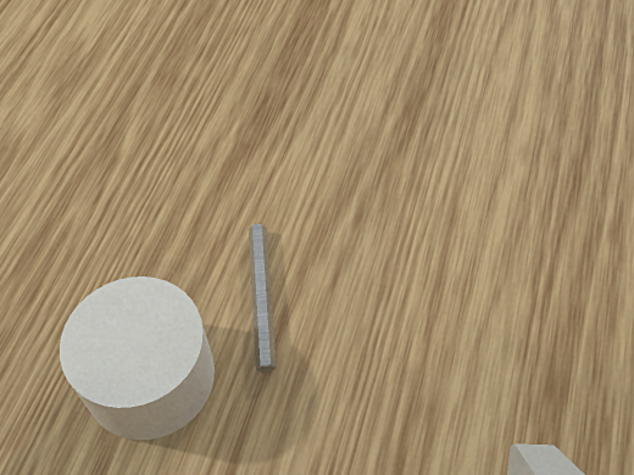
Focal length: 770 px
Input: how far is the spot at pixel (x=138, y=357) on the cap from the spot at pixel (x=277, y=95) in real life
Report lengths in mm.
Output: 123
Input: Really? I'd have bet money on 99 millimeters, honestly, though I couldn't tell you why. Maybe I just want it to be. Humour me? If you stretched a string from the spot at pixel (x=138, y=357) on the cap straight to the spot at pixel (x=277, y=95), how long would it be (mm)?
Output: 123
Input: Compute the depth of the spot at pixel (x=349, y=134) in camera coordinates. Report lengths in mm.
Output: 273
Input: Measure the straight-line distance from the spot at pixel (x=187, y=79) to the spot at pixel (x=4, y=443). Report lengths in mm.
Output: 146
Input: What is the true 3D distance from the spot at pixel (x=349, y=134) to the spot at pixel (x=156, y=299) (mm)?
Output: 100
